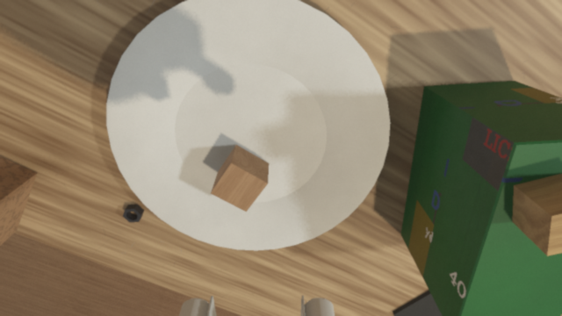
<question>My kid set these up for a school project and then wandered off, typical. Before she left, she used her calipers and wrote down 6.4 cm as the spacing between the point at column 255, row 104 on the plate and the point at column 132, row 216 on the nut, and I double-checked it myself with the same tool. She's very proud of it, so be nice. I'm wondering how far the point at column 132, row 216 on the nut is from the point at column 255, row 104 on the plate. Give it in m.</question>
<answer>0.064 m</answer>
